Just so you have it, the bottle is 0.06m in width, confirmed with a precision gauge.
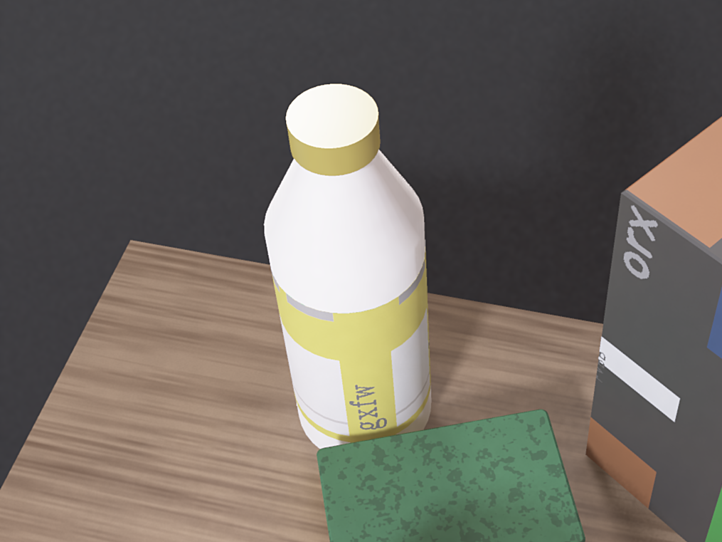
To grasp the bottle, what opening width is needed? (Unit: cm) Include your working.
Actual span ≈ 6.0 cm (your figure)
There's nothing to calculate: the width is 6.0 cm.
